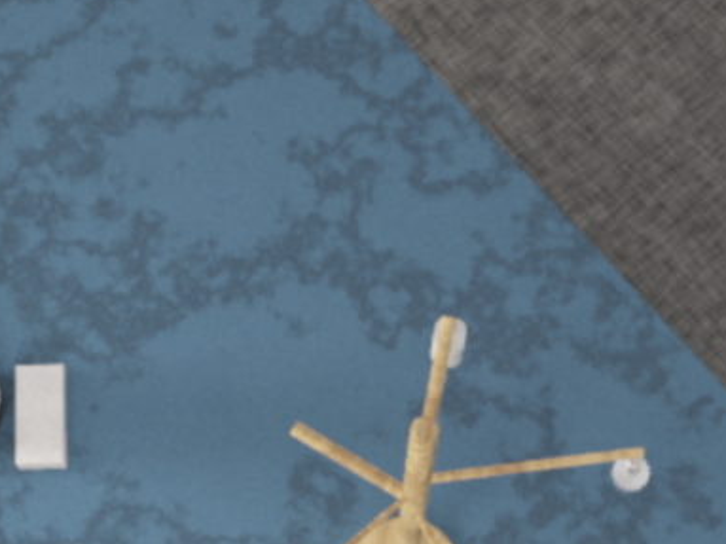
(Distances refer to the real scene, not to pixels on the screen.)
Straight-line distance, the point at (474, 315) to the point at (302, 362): 17cm.
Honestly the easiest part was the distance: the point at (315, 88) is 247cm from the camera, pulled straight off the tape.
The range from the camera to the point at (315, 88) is 247cm.
